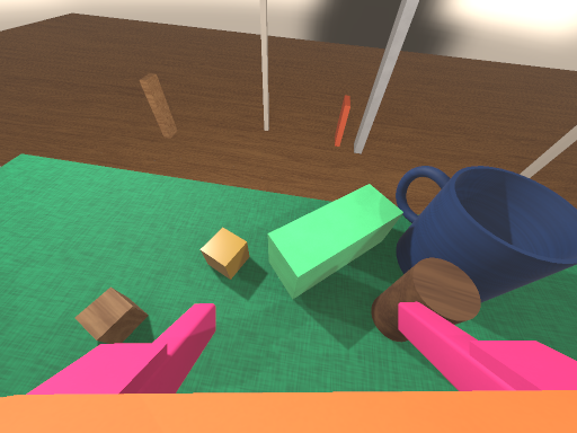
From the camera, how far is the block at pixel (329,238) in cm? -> 17.1
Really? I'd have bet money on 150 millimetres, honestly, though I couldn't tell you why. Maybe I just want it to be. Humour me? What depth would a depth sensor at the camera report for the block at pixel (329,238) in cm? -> 17.1
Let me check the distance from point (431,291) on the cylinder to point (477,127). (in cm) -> 270.9
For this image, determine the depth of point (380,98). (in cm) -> 136.1
